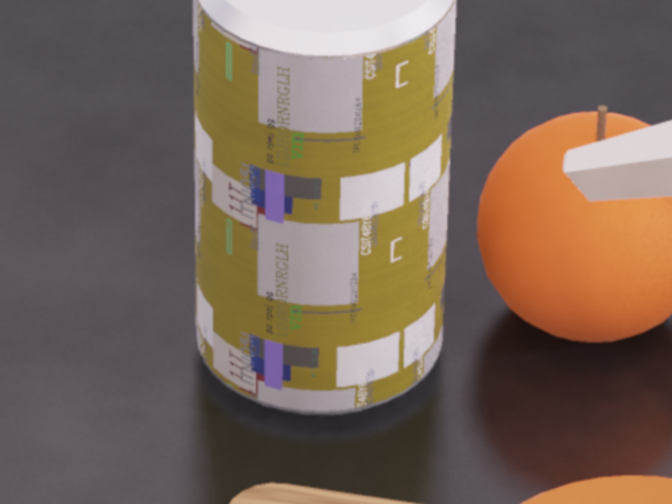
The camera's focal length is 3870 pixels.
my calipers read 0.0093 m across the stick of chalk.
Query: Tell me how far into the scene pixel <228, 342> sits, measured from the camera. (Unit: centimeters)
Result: 101.4 cm
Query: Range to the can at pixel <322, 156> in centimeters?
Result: 96.4 cm
